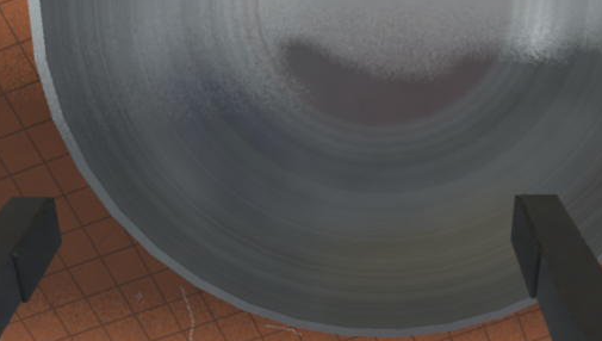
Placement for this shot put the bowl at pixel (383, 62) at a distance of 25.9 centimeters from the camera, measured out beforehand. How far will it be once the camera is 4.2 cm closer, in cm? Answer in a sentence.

That comes to 21.7 cm.

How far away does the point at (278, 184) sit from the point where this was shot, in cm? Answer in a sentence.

Relative to the camera, the point at (278, 184) sits at a depth of 26.8 cm.

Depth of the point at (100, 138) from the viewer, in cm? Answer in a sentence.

In camera coordinates, the point at (100, 138) has a depth of 23.7 cm.

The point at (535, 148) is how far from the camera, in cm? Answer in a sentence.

The point at (535, 148) is at a depth of 25.7 cm.

